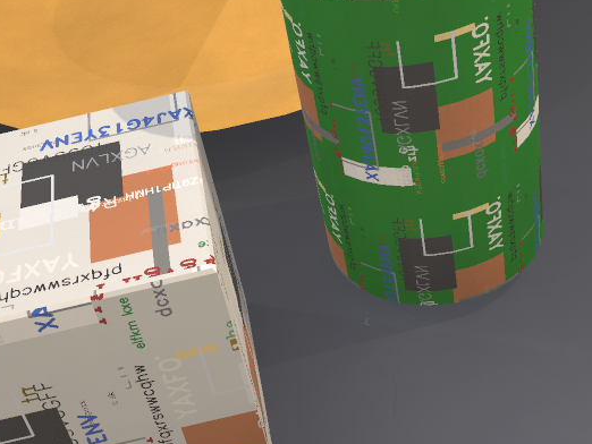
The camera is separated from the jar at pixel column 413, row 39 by 26 cm.
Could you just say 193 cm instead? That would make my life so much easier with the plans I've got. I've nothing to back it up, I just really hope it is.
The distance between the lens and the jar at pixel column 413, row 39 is 26 cm.
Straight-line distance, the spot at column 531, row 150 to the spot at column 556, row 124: 8 cm.
